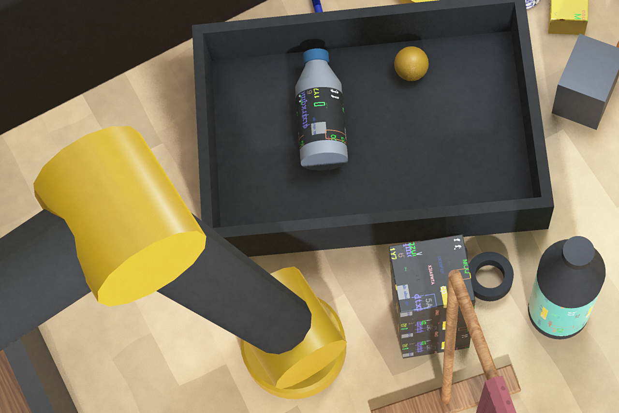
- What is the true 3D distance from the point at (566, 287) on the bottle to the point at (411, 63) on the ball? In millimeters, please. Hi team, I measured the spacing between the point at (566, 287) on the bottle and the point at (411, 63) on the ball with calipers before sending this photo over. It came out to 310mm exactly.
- 310mm
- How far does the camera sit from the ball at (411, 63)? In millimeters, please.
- around 1369mm
